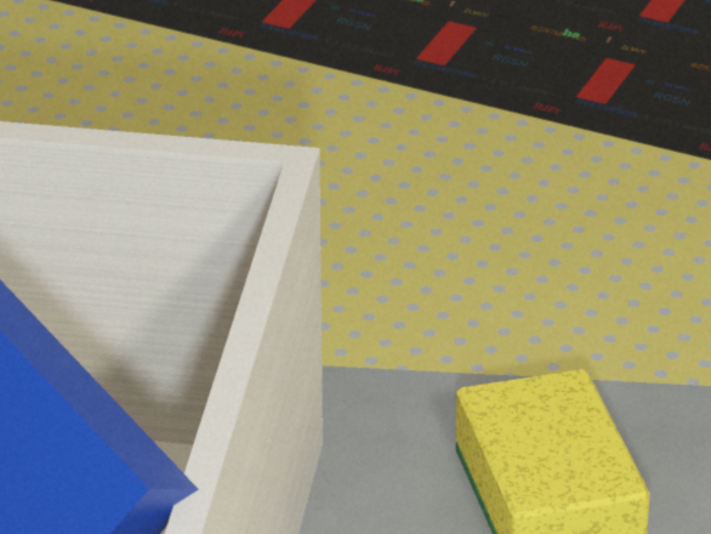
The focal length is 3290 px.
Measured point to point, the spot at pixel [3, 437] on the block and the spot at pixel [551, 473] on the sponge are 1.1 feet apart.
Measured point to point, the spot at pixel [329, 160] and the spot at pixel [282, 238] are 1.2 feet apart.
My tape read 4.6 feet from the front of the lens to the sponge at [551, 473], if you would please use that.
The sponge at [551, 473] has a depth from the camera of 4.6 feet.
